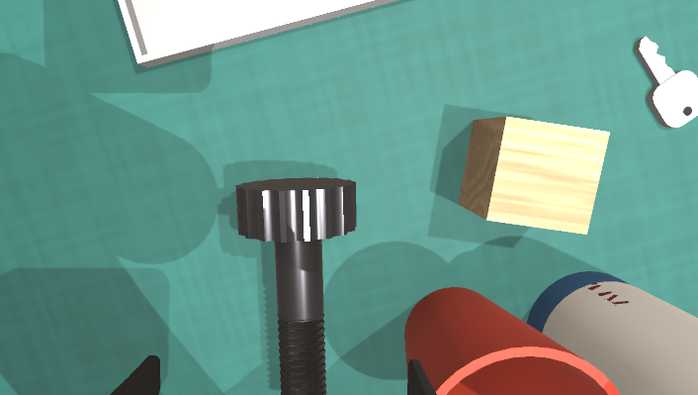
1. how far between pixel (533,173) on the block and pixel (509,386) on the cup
approximately 9.5 centimetres
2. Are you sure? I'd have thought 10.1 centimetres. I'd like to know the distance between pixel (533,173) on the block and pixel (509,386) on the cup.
approximately 9.5 centimetres
